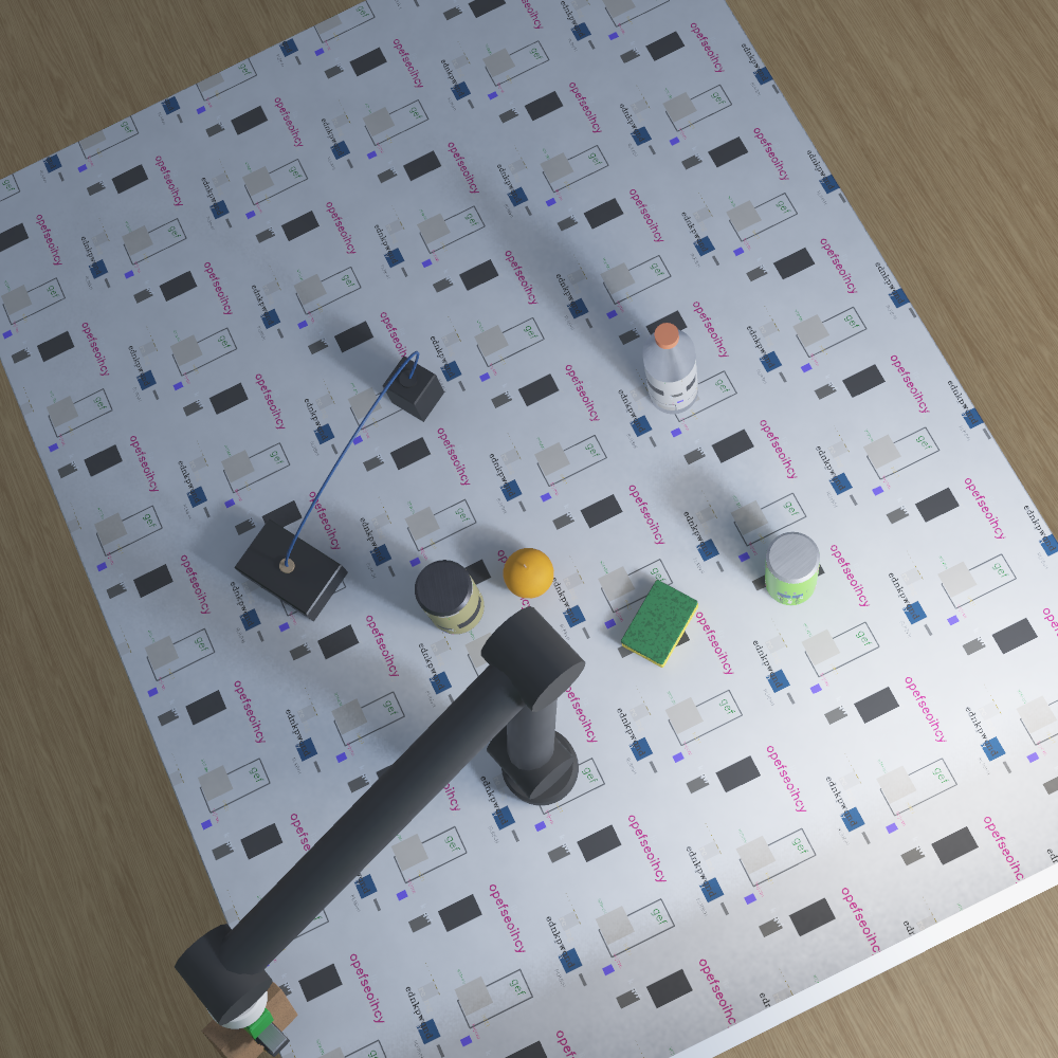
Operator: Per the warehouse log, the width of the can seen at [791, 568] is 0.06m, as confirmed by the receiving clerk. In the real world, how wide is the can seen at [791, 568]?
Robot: 0.06m
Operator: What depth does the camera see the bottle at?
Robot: 1.98m
